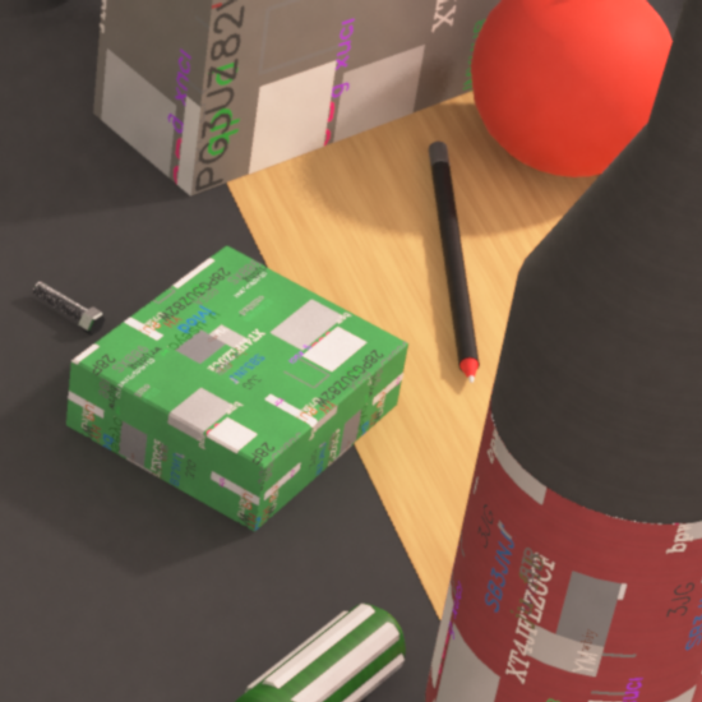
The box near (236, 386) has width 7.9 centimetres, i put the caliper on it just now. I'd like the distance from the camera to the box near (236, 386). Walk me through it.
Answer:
Physical span = 7.9 cm (from the question)
Endpoints: (125, 320), (348, 447)
Apparent span = √((348 − 125)² + (447 − 320)²) = 257 px
Focal length ≈ 2610 px
Distance from the camera = focal length × physical span ÷ apparent span = 2610 × 7.9 ÷ 257 = 80.2 cm
